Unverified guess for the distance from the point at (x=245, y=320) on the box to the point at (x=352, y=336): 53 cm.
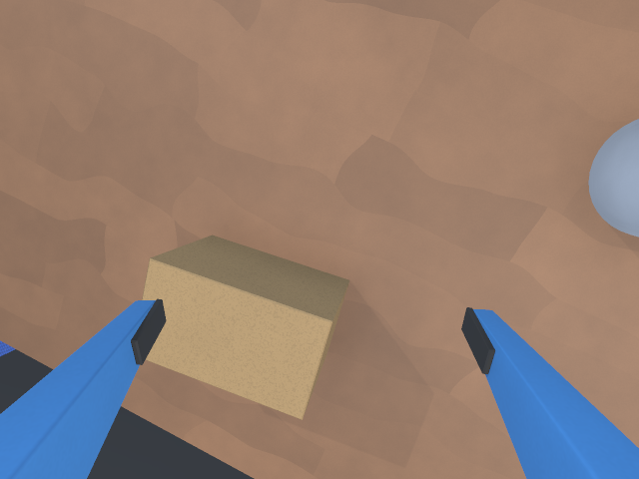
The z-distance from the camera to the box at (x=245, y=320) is 21.8 cm.
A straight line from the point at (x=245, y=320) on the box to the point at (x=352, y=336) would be 10.3 cm long.
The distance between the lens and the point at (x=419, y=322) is 28.1 cm.
